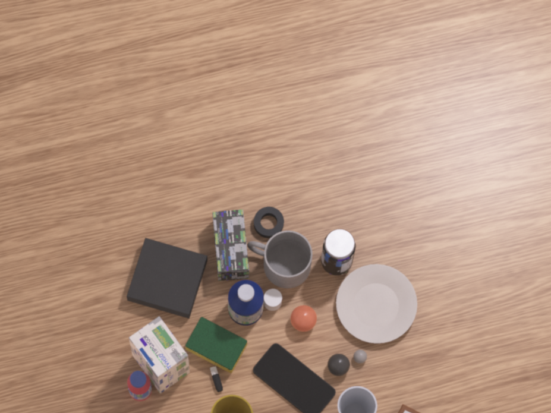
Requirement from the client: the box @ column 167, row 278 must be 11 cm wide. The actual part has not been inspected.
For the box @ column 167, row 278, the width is 12 cm.
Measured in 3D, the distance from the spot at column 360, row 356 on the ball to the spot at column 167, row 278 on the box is 39 cm.
